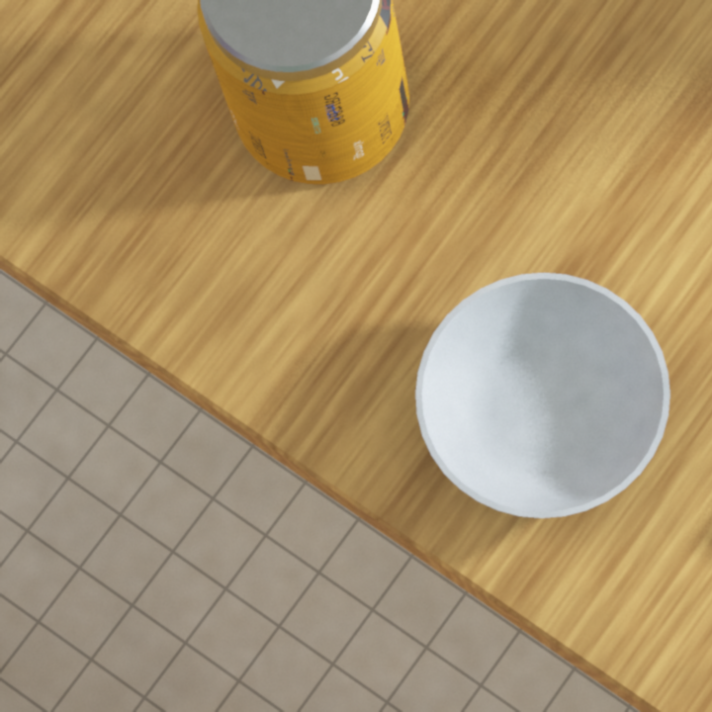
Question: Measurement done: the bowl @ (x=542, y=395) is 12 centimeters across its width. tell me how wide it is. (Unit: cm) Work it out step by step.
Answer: Physical size ~ 12.0 cm, as given
No estimate is needed, so the answer is 12.0 cm.
